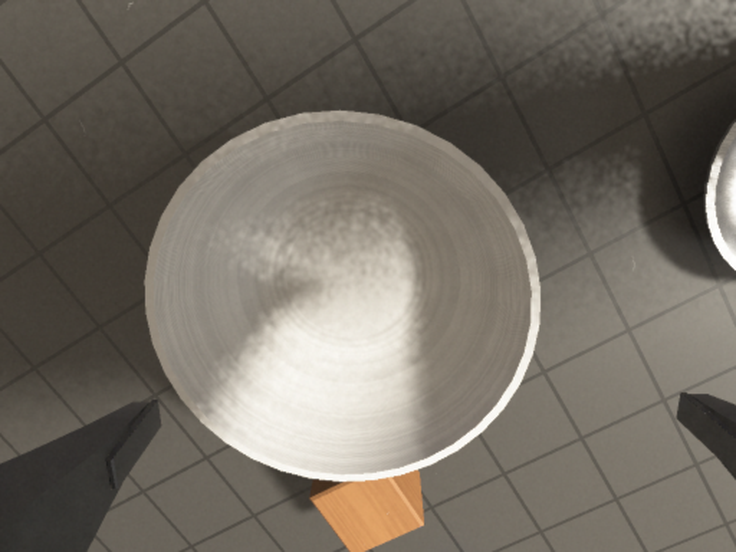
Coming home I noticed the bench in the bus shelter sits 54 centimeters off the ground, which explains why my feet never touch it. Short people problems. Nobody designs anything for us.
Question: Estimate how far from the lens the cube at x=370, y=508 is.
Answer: About 22 centimeters from the camera.

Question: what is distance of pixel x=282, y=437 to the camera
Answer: Depth: 20 centimeters.

